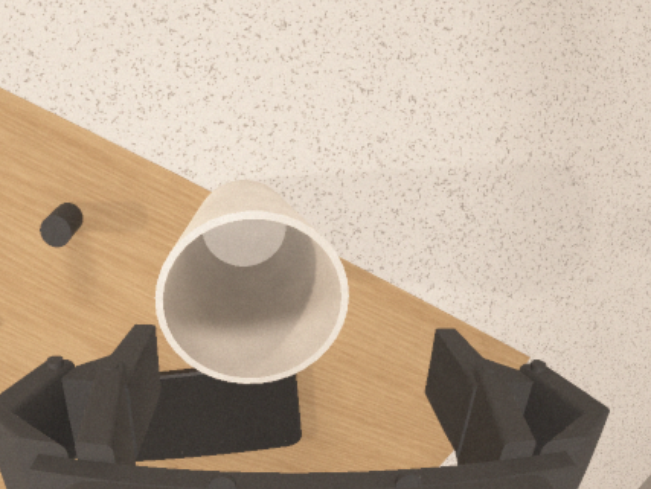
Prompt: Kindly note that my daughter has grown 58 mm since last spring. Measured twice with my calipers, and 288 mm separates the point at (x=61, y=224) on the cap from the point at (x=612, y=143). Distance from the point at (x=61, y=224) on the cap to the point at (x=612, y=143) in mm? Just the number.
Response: 288

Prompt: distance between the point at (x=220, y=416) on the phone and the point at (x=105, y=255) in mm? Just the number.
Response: 108

